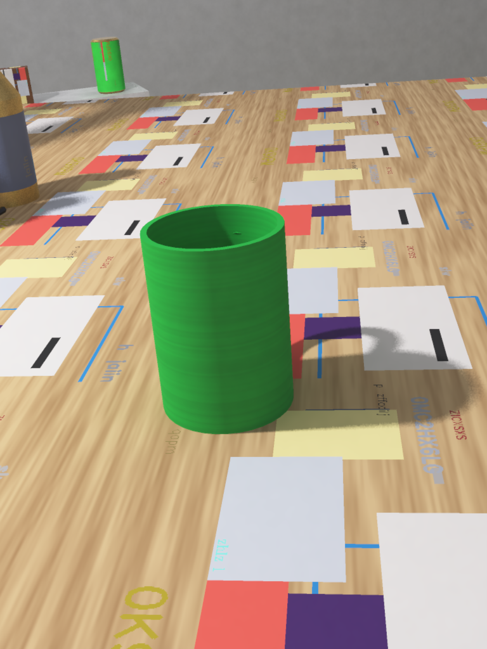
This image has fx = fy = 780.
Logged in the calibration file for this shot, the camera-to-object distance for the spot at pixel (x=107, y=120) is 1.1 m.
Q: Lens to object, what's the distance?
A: 1.1 m
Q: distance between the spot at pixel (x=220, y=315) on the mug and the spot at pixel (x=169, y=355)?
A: roughly 0.036 m
